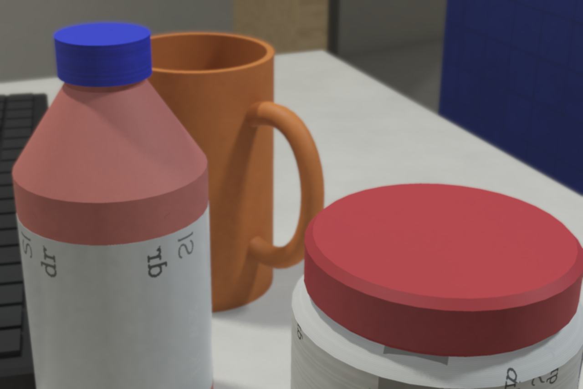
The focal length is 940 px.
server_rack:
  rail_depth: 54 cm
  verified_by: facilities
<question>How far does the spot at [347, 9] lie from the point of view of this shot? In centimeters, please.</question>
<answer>400.1</answer>
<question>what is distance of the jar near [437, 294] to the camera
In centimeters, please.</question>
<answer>20.7</answer>
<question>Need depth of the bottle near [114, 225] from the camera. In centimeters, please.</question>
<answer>29.1</answer>
